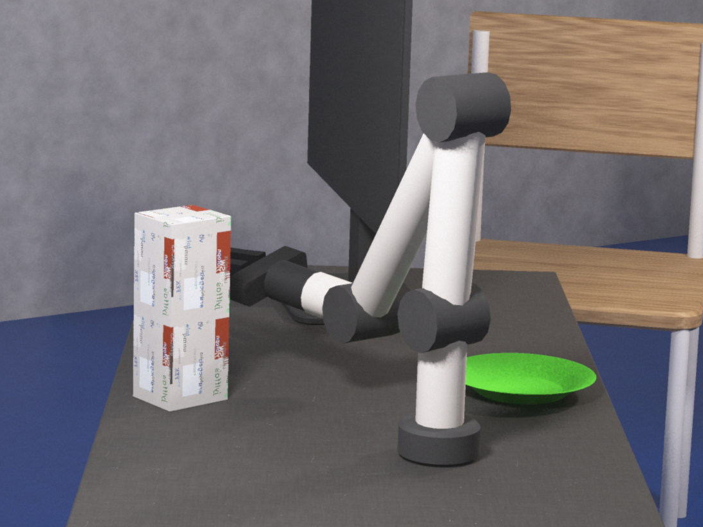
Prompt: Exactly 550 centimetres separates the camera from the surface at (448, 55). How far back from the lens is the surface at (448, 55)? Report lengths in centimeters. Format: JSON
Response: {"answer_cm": 550}

